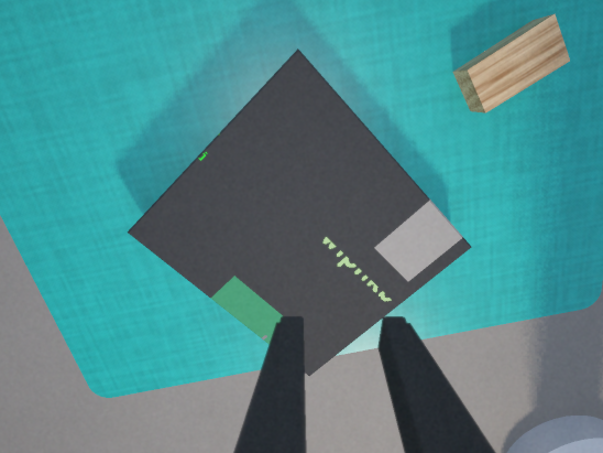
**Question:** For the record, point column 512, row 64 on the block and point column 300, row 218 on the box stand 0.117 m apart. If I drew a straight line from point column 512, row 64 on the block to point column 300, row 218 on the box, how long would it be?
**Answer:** 0.117 m

